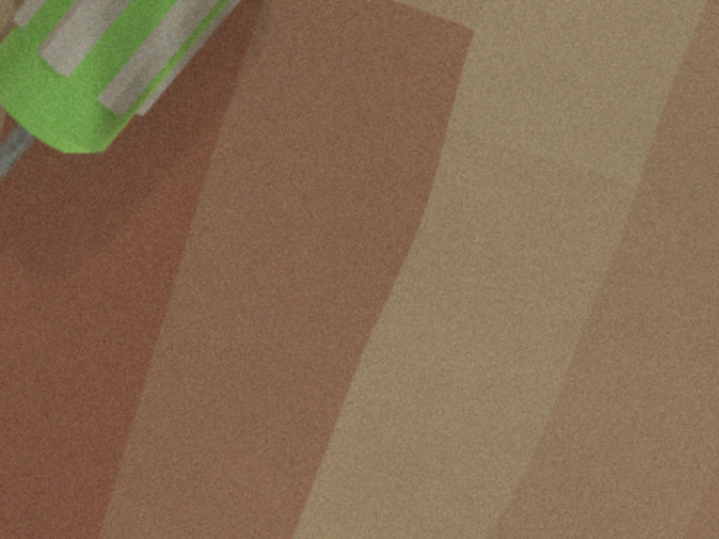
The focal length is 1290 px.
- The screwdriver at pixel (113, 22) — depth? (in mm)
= 166
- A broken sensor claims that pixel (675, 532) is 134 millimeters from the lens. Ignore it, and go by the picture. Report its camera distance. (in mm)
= 234
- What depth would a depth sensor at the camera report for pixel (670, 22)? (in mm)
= 199
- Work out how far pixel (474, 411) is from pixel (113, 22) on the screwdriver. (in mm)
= 93
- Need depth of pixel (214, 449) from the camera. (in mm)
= 215
